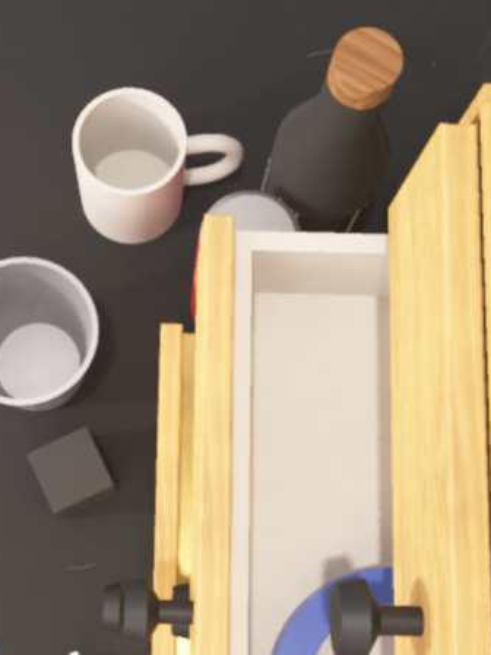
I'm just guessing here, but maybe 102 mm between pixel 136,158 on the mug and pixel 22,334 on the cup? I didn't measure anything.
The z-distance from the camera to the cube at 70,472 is 605 mm.
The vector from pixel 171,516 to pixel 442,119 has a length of 337 mm.
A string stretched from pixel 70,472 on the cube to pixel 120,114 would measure 219 mm.
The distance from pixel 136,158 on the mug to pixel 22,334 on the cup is 139 mm.
